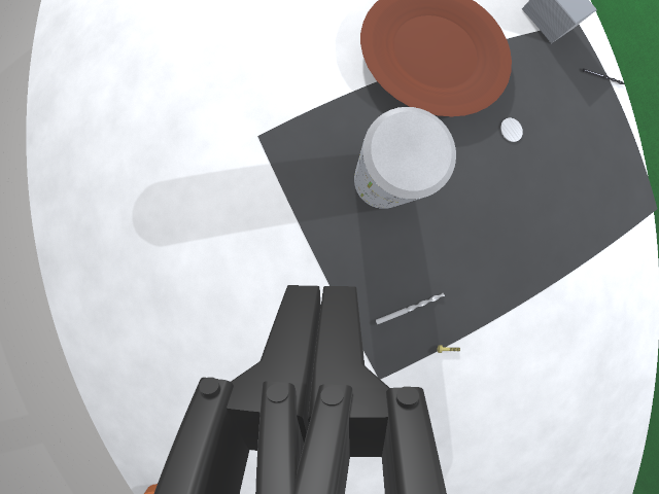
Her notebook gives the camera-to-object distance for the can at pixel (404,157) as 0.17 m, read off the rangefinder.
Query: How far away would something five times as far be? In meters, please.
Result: That would be 0.85 m.
